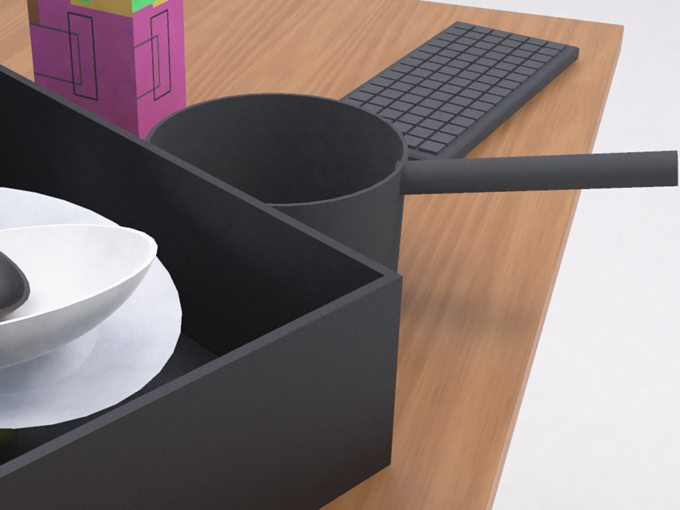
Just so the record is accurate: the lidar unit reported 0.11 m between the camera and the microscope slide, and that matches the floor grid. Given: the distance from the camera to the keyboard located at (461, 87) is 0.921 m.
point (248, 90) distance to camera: 0.937 m
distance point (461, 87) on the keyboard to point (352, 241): 0.309 m
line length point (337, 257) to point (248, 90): 0.414 m
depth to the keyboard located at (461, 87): 0.921 m
